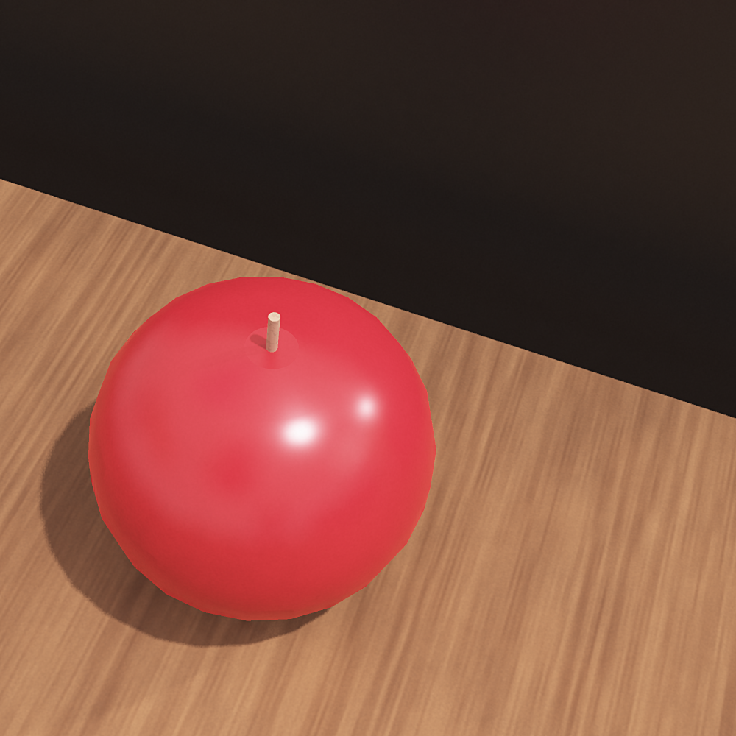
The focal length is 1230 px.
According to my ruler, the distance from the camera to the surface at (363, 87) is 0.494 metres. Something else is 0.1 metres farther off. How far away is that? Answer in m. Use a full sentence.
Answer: That comes to 0.594 metres.
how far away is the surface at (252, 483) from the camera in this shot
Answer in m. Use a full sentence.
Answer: The distance from the camera to the surface at (252, 483) is 0.342 metres.
